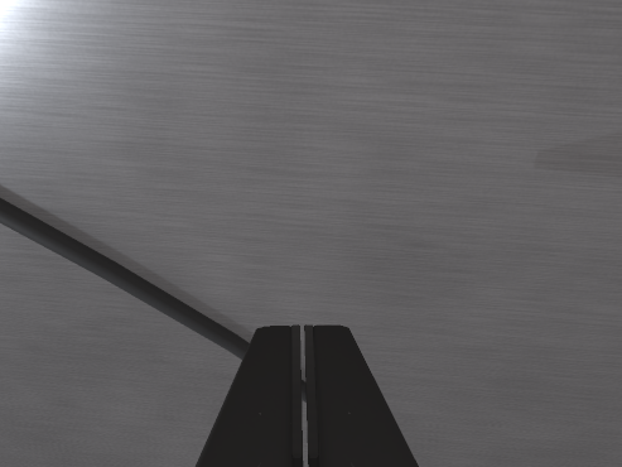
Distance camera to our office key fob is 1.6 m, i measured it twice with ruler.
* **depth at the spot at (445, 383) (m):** 0.187
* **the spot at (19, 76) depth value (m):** 0.111
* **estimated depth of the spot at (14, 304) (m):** 0.167
